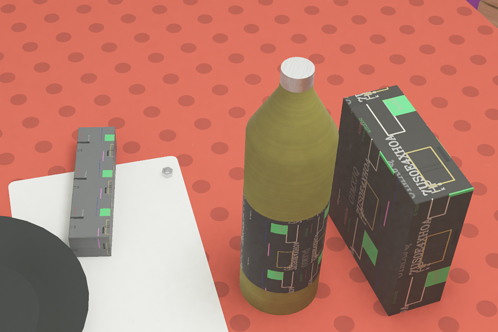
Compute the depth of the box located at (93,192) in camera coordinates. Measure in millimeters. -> About 1112 millimetres
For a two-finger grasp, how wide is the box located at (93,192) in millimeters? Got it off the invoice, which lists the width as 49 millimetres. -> 49 millimetres
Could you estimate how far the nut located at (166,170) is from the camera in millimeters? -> About 1192 millimetres
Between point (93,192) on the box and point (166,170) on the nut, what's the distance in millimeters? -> About 113 millimetres
